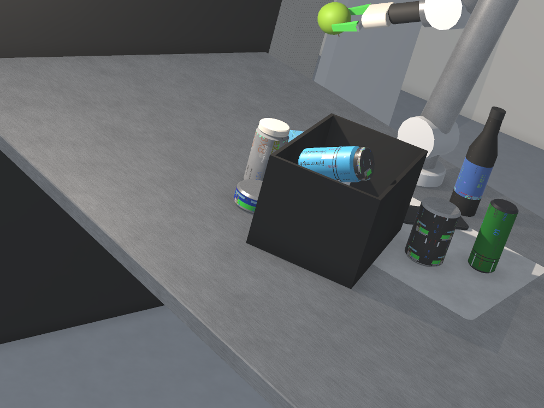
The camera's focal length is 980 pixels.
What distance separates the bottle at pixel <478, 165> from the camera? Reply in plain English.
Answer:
Measured from the camera, the bottle at pixel <478, 165> is 1.98 meters away.
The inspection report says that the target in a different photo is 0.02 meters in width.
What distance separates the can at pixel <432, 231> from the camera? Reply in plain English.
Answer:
The camera is separated from the can at pixel <432, 231> by 1.74 meters.
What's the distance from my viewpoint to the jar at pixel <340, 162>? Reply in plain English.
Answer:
Measured from the camera, the jar at pixel <340, 162> is 1.63 meters away.
